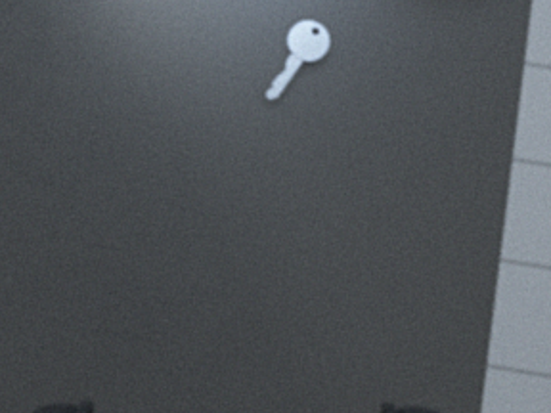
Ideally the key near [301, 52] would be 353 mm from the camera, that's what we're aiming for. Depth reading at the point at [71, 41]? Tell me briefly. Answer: Estimated at 299 mm.
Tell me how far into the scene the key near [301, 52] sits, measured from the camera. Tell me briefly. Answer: Depth: 306 mm.
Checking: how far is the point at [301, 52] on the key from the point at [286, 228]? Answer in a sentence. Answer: It's about 87 mm.
